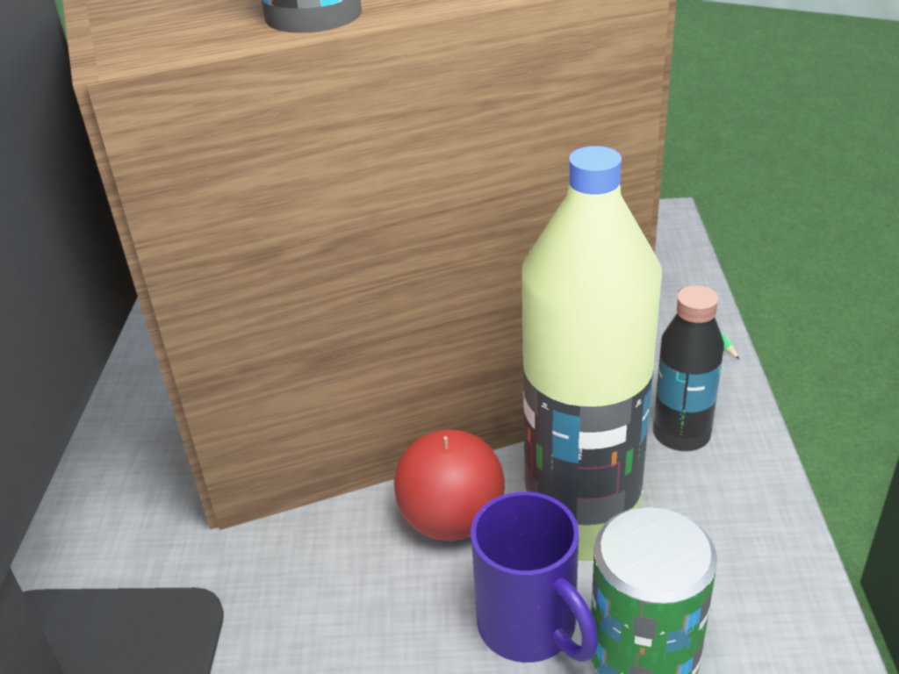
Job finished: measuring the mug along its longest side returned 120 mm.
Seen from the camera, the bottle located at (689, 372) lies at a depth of 804 mm.
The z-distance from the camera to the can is 606 mm.
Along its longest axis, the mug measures 120 mm.
